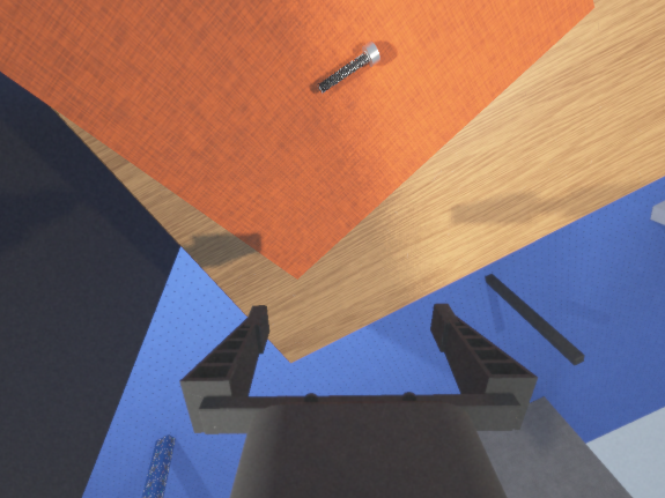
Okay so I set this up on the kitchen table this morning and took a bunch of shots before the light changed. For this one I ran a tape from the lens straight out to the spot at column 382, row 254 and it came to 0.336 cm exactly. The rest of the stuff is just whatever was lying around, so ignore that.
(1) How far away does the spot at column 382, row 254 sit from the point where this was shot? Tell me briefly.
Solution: It looks closer to 0.336 m, so I'd double-check that 0.336 cm.
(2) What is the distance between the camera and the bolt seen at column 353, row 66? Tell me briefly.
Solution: 0.226 m from the camera.
